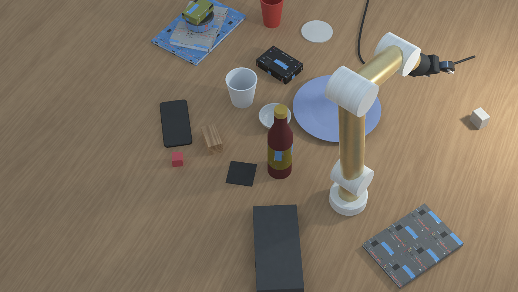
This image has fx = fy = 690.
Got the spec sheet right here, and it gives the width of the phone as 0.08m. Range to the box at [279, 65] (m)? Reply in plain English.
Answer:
The depth is 2.12m.
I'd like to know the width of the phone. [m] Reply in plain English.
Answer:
Based on your figure, 0.08m.
